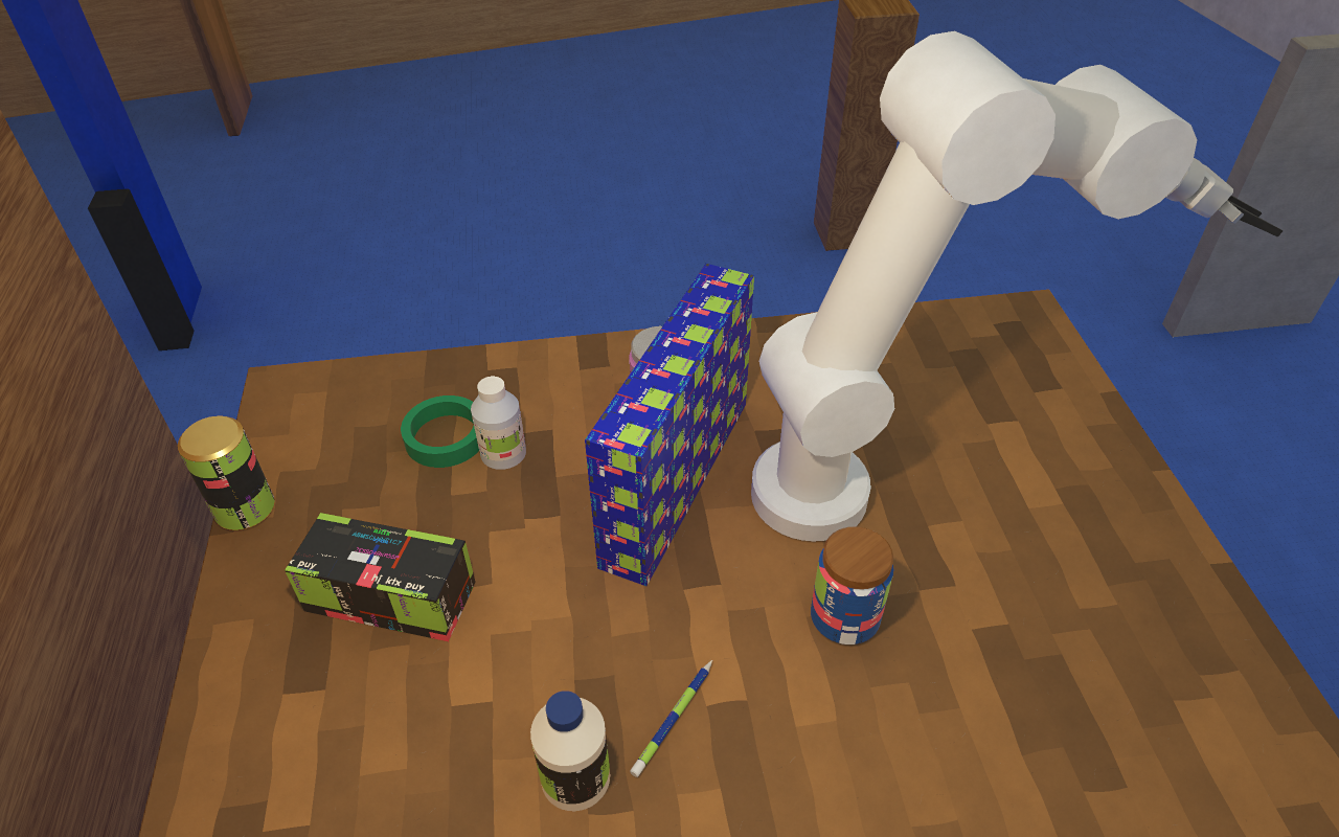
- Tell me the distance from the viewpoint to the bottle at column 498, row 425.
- 1.108m
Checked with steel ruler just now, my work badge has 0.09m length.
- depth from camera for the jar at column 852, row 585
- 0.918m
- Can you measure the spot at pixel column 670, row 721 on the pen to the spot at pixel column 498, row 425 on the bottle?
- 0.385m
